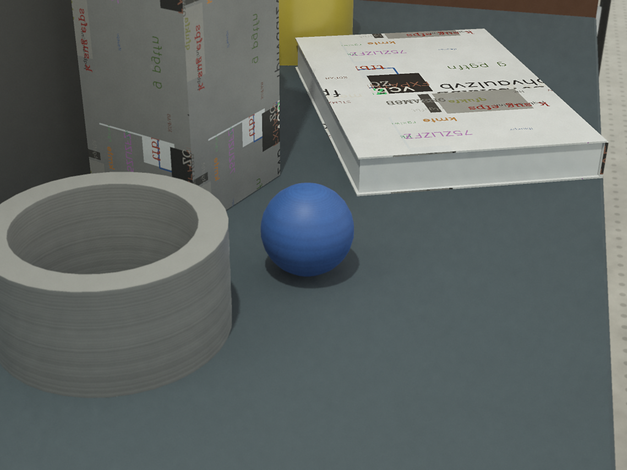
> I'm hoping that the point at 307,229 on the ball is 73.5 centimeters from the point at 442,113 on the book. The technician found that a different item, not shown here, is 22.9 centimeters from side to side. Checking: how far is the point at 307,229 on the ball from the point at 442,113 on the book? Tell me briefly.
It's about 17.6 centimeters.
